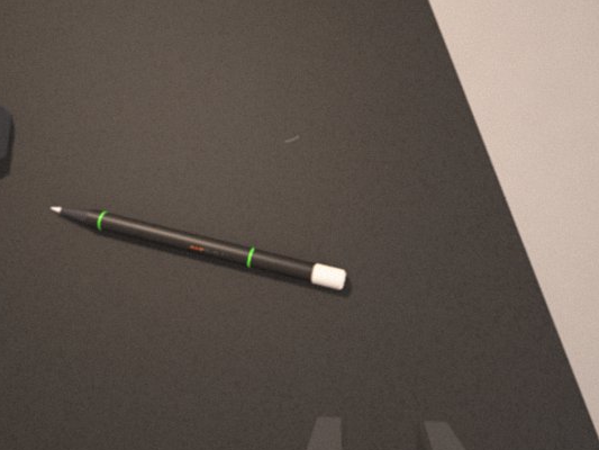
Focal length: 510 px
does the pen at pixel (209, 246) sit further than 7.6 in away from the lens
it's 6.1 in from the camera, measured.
no
